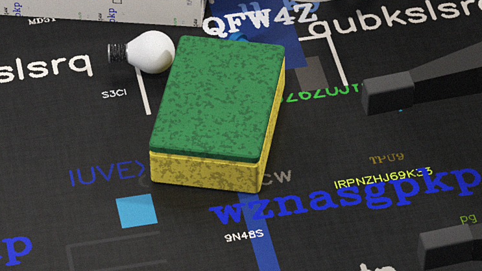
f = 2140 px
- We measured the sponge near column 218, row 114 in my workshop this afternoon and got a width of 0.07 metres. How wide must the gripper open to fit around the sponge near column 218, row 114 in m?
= 0.07
